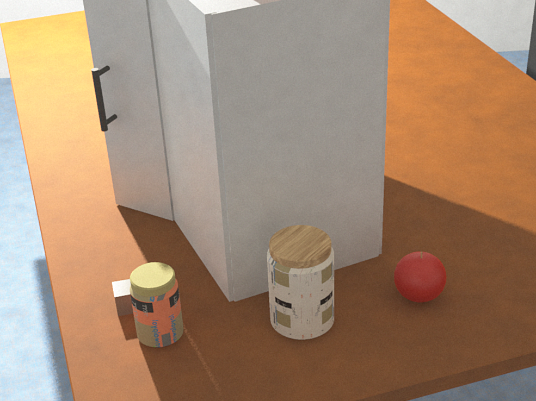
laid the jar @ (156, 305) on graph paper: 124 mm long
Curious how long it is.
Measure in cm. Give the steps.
True span ≈ 12.4 cm (given)
Answer: 12.4 cm
